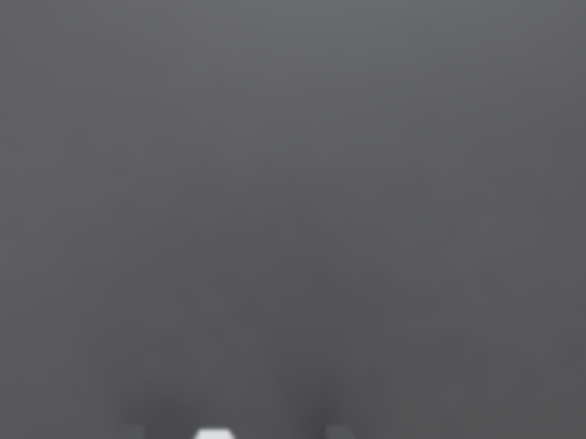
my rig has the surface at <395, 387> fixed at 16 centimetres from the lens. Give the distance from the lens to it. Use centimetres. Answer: 16 centimetres.
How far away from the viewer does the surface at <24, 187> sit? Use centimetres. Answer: 15 centimetres.
